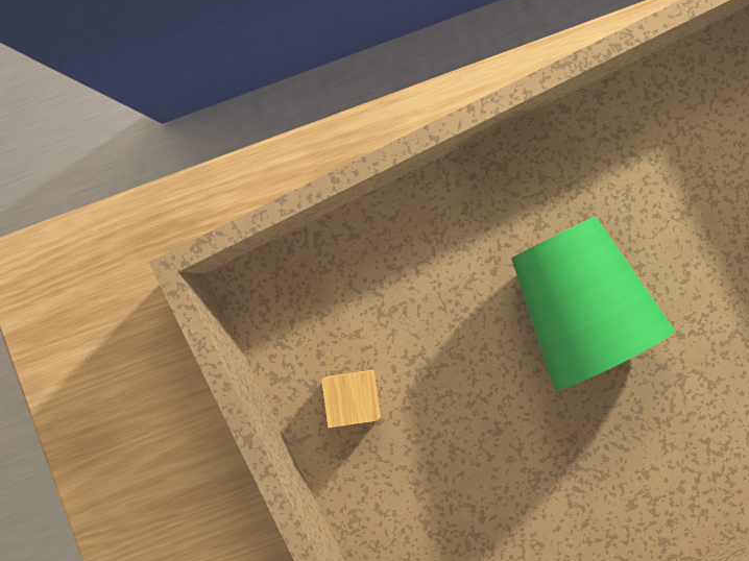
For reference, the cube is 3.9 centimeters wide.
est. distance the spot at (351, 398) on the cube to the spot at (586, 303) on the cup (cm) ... 19.2
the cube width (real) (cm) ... 3.9
